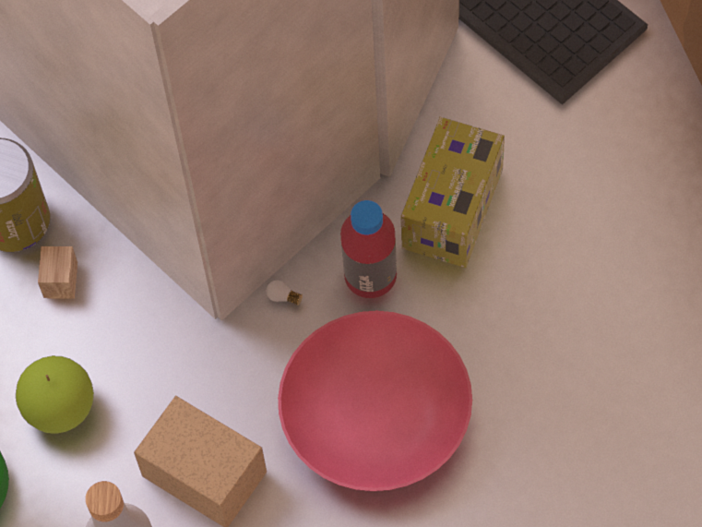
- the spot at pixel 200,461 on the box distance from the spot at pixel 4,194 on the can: 0.33m
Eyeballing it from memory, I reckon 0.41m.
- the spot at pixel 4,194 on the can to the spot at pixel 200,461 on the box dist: 0.33m
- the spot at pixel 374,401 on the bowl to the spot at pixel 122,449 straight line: 0.25m
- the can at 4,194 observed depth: 2.04m
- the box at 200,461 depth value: 1.96m
